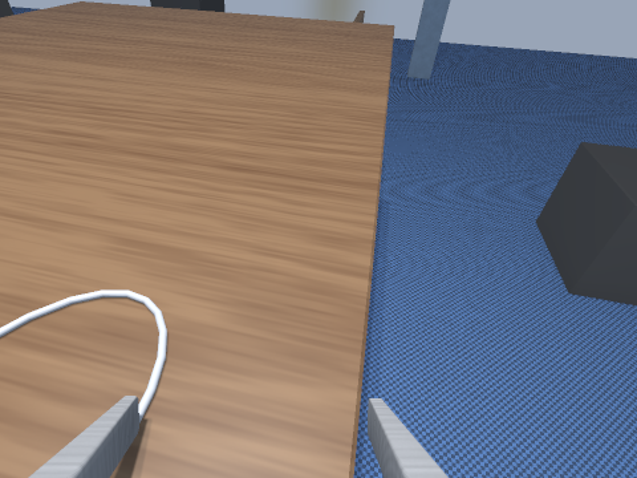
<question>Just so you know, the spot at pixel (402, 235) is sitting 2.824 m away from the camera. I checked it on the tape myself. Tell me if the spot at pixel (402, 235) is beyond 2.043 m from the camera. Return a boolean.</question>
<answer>True</answer>
